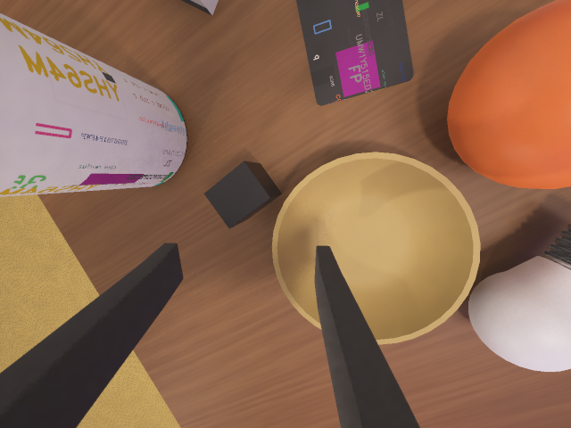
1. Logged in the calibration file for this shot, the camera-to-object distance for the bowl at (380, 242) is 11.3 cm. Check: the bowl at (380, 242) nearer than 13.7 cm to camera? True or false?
True.
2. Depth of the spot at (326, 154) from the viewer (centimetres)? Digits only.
11.5
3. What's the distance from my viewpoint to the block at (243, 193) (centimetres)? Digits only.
10.1
